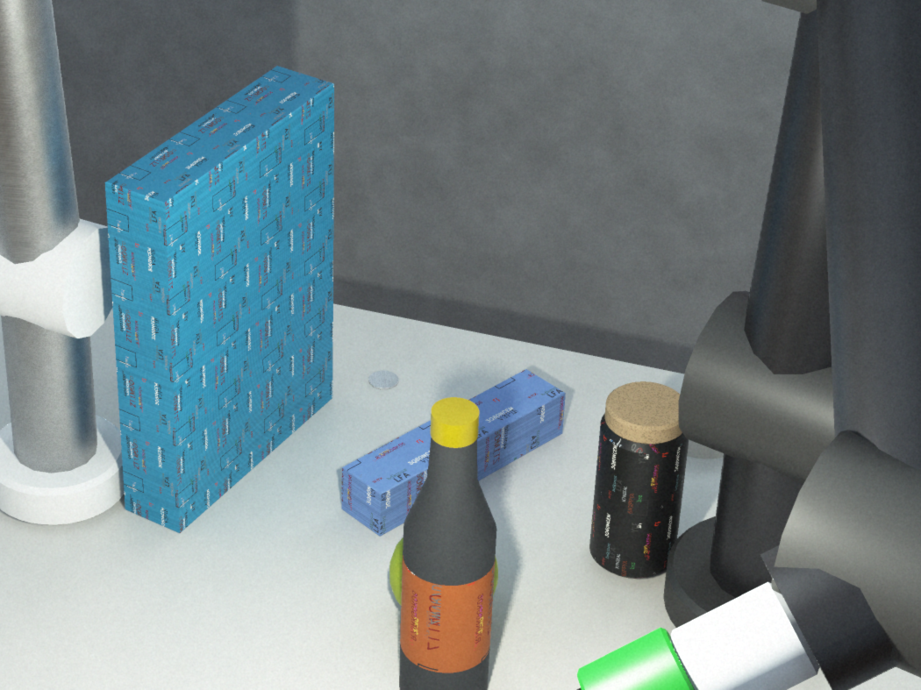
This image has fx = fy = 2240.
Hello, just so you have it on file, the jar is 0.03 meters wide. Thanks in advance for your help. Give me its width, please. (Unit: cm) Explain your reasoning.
Real span = 3.0 cm (given)
Answer: 3.0 cm
